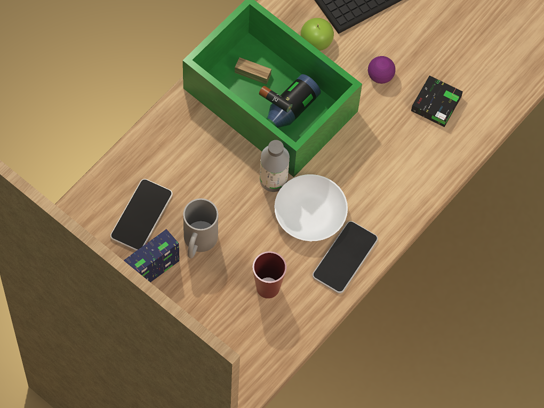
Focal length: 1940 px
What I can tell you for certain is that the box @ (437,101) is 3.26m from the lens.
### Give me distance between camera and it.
3.26m.

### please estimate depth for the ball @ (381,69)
That's 3.26m.

